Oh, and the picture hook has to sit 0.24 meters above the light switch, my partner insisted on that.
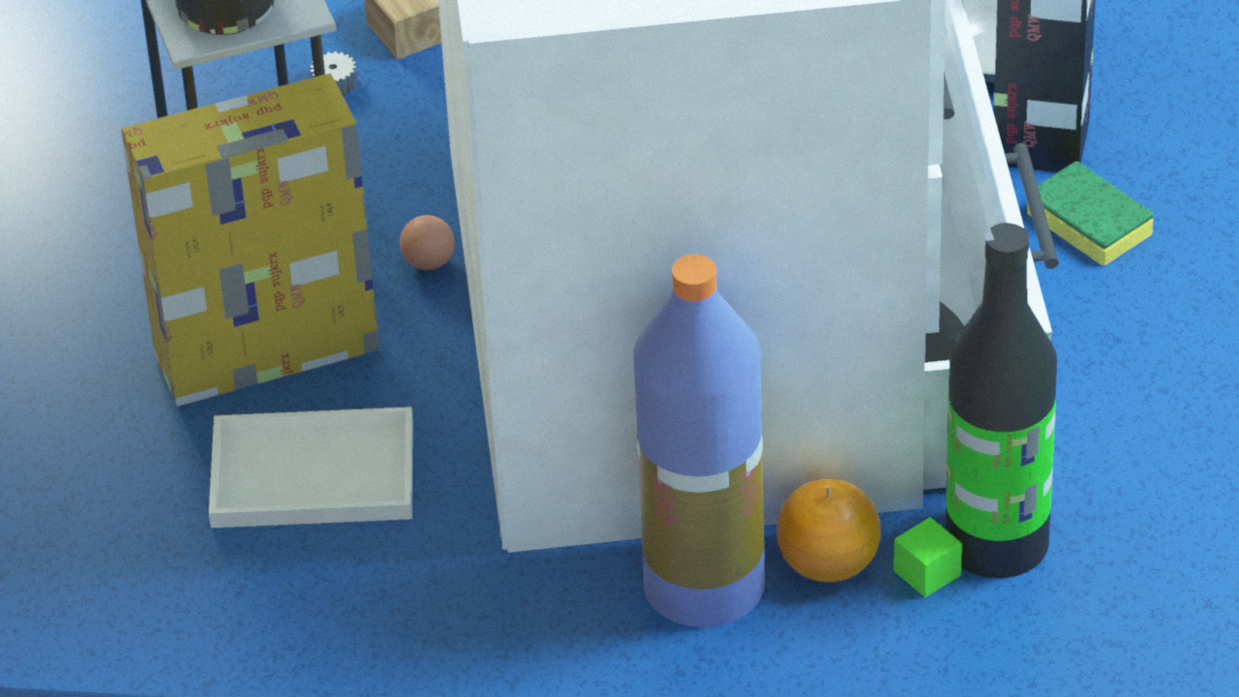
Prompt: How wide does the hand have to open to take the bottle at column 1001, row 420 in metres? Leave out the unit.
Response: 0.07

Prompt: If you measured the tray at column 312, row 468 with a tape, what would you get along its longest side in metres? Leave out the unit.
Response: 0.15

